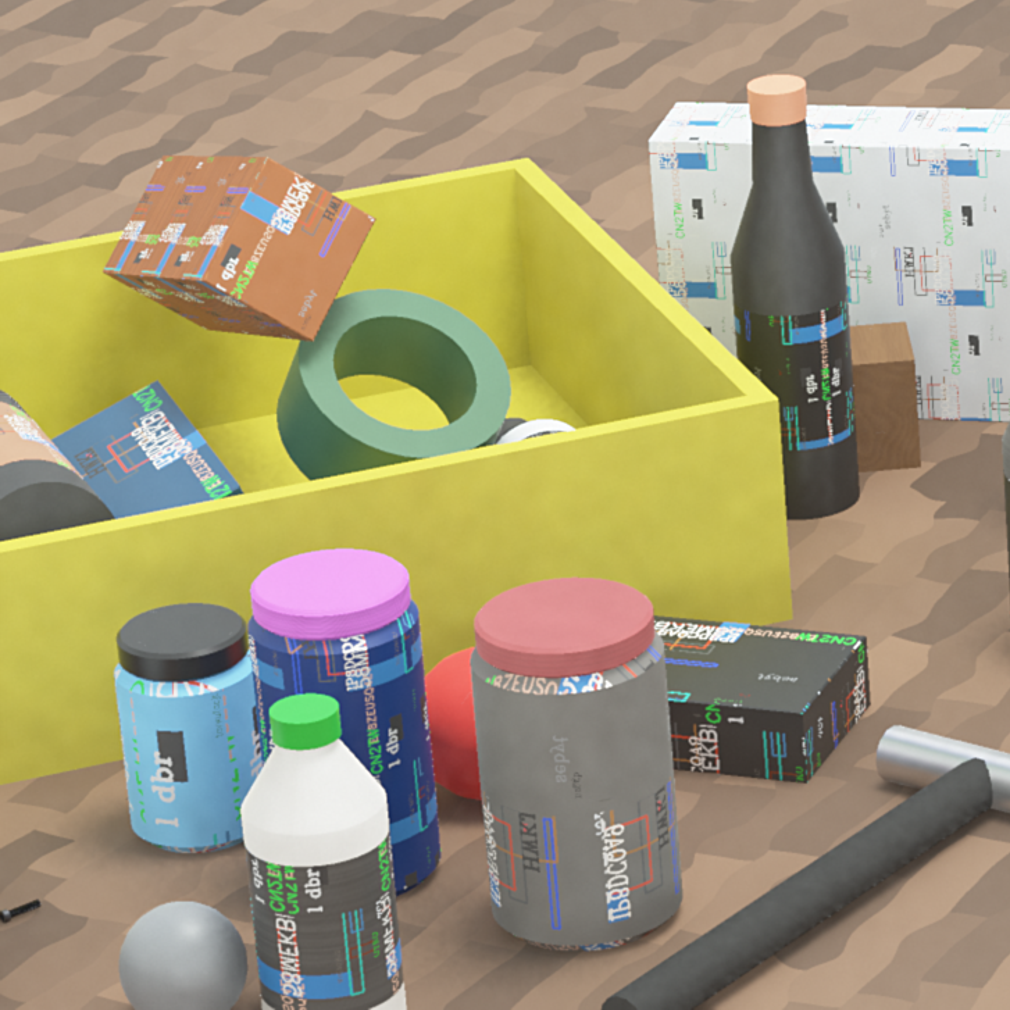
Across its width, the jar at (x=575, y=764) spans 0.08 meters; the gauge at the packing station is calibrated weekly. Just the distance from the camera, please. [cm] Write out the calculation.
Actual size = 8.0 cm (your figure)
Endpoints: (480, 772), (671, 756)
Size in pixels = sqrt((671 - 480)**2 + (772 - 756)**2) = 192 px
Focal length ~ 6130 px
Distance from the camera = focal length * actual size / size in pixels = 6130 * 8.0 / 192 = 255.4 cm
